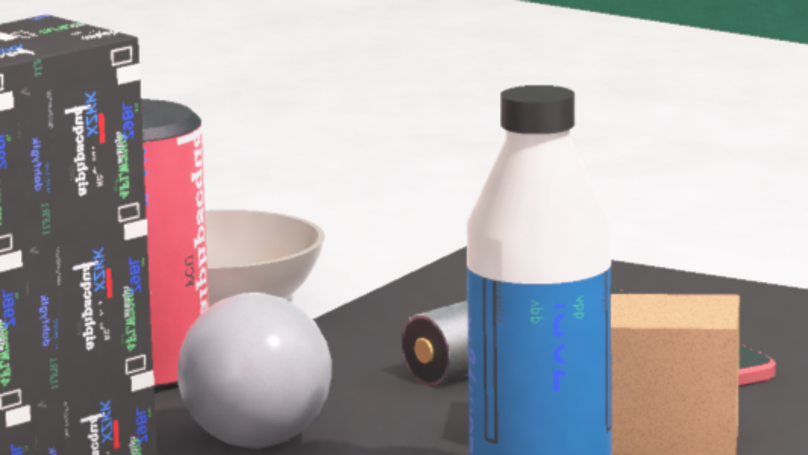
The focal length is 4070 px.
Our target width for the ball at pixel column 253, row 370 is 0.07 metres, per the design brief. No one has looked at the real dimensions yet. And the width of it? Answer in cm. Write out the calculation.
Depth ~ 173.9 cm
Opposite edges: (178, 370), (331, 370)
Size in the image = 331 - 178 = 153 px
Actual size = depth * size in the image / focal length = 173.9 * 153 / 4070 = 6.5 cm
